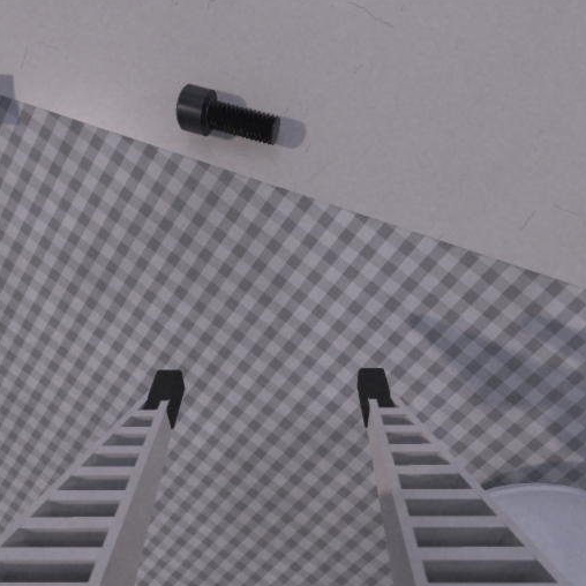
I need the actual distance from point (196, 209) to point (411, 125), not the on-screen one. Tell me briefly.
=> Roughly 13.6cm.
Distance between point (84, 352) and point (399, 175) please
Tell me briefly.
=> About 24.8cm apart.
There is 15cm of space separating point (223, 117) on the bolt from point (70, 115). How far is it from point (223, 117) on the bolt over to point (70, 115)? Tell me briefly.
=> It's 15cm, as stated.
